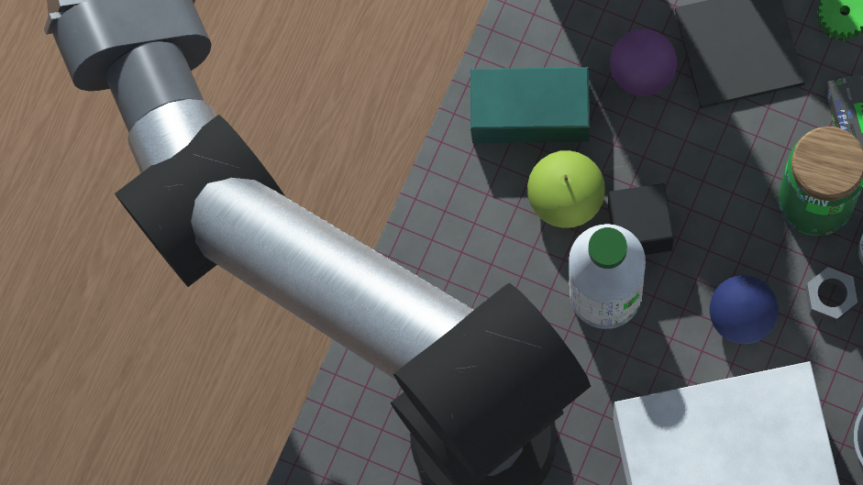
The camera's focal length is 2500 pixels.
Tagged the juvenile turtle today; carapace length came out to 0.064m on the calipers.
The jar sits 1.99m from the camera.
